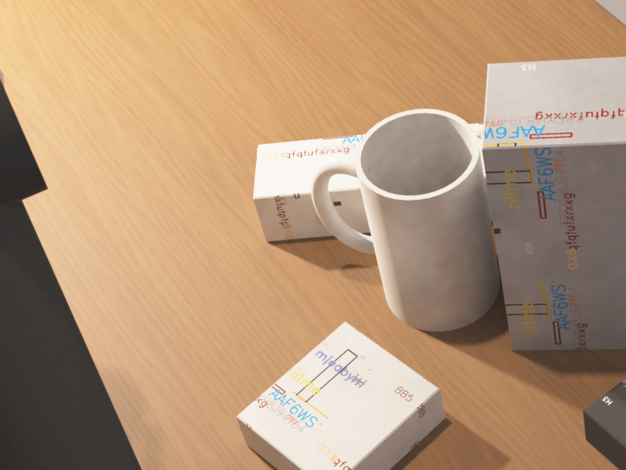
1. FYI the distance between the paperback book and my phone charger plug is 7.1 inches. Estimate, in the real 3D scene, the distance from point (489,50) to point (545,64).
9.9 inches
